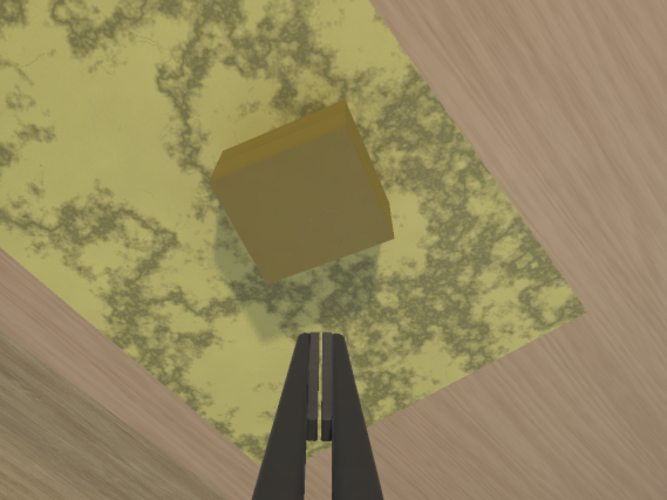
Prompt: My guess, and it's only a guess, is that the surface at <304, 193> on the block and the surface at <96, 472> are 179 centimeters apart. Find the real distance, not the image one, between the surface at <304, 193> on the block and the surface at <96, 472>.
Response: Approx. 136.5 centimeters.

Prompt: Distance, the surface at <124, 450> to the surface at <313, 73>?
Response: Approx. 129.3 centimeters.

